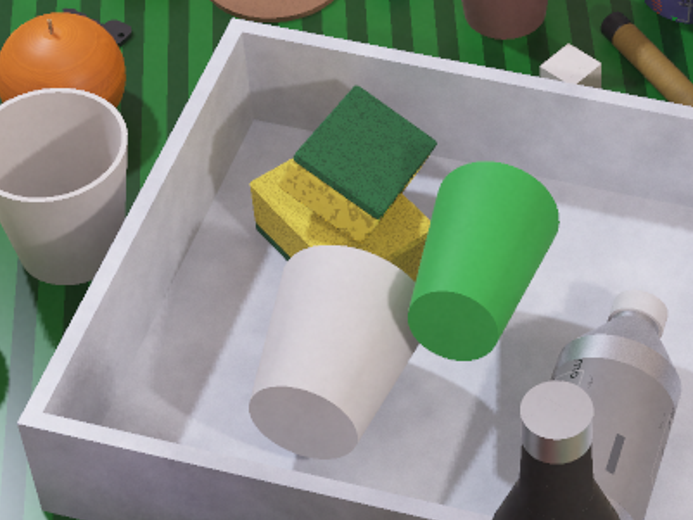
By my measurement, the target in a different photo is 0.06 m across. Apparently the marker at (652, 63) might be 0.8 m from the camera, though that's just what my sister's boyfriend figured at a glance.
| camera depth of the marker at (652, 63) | 1.4 m |
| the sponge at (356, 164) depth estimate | 1.3 m |
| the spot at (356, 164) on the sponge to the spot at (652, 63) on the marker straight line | 0.2 m |
